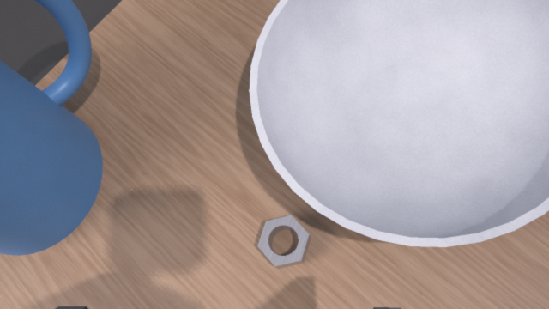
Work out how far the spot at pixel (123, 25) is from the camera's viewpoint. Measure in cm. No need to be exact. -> approximately 26 cm
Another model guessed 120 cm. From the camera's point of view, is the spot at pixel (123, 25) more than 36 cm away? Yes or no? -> no
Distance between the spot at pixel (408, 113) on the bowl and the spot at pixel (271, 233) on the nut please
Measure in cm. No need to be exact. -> approximately 8 cm
